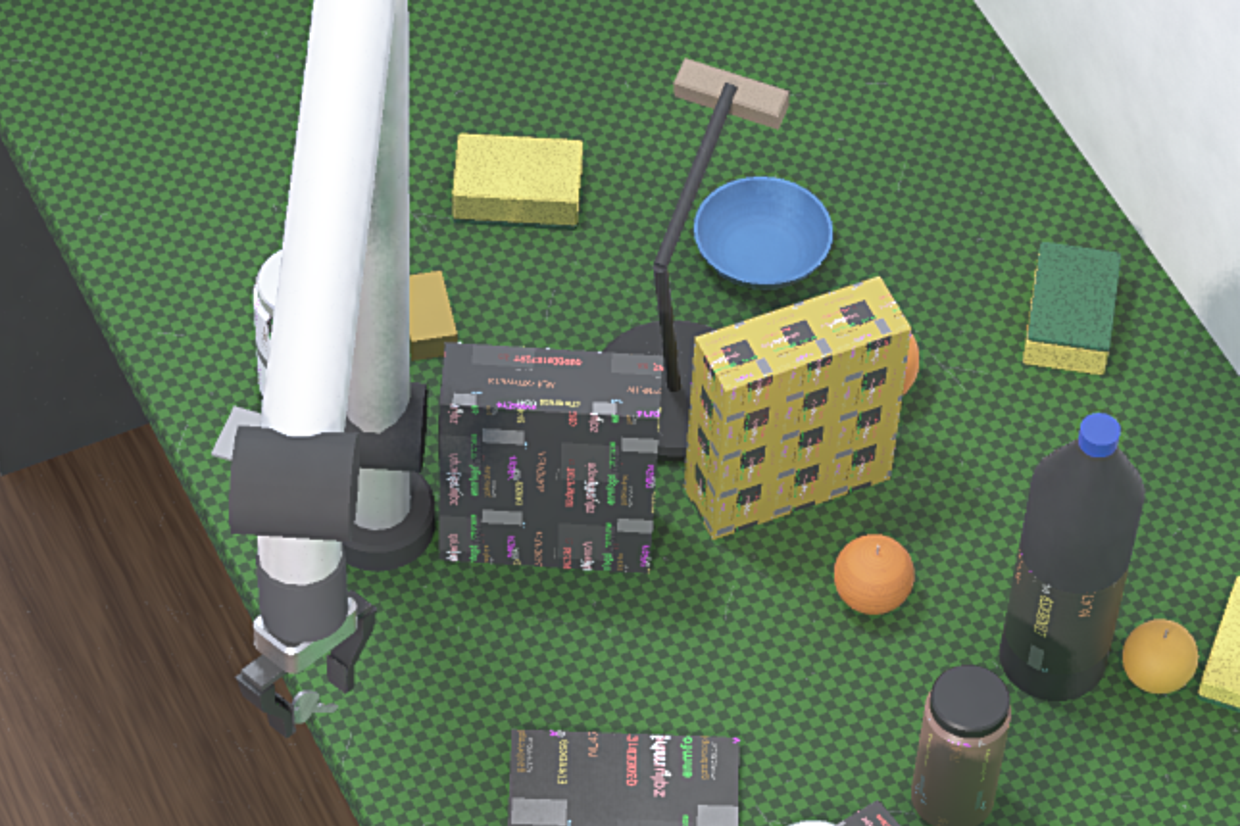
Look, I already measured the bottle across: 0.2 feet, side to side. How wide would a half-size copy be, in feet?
0.1 feet
